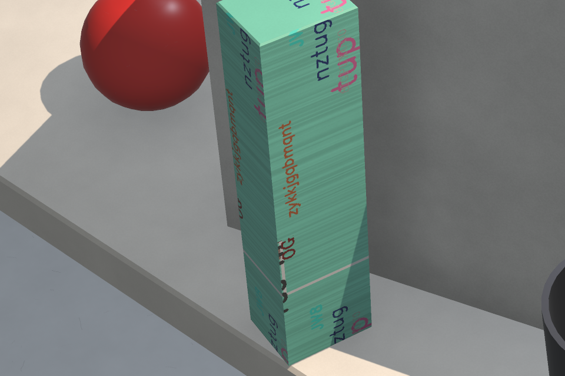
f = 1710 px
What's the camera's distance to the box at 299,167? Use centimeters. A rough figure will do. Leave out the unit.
75
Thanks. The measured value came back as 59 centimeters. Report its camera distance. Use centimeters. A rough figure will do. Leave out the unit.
59
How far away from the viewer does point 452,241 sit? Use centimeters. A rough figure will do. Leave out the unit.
65
